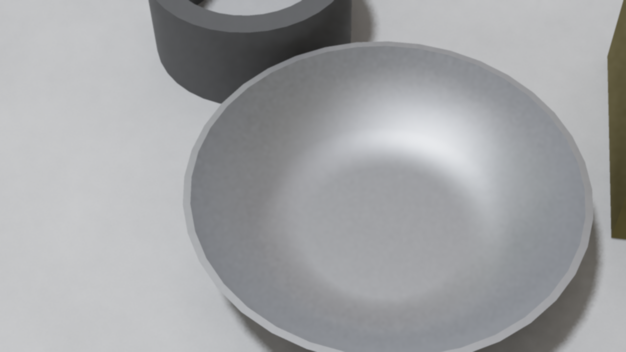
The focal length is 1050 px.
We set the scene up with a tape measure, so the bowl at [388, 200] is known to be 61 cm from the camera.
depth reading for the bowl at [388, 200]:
61 cm
